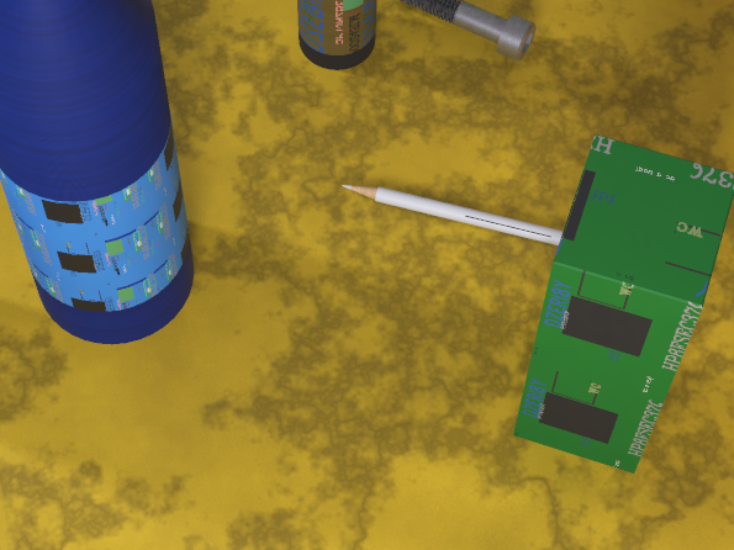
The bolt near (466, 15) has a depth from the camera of 103 cm.
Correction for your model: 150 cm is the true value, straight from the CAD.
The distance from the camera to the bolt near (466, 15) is 150 cm.
